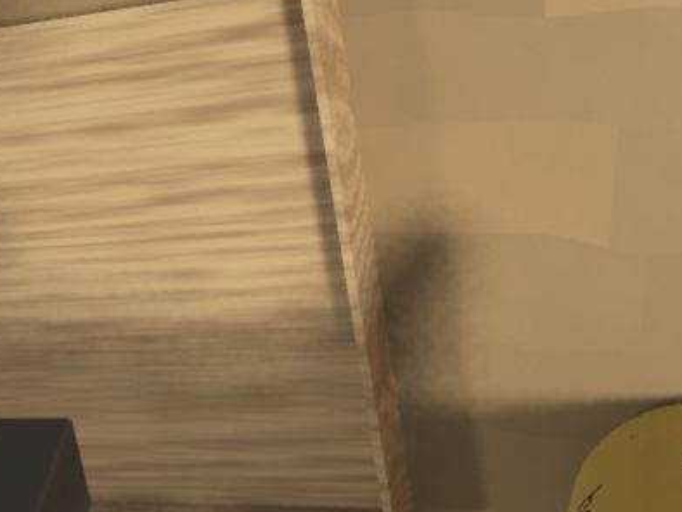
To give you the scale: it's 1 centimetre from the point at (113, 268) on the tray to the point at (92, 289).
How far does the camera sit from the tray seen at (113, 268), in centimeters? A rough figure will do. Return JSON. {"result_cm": 27}
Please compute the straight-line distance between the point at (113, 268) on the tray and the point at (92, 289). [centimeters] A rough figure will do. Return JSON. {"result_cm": 1}
